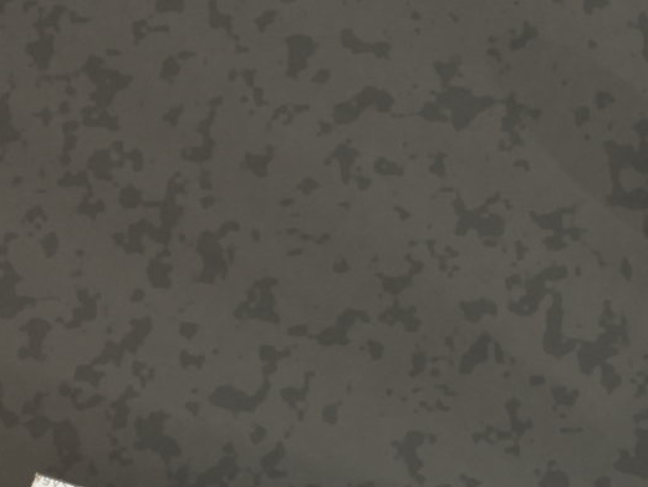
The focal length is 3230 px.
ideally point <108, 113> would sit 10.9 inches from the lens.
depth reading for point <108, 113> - 35.5 inches.
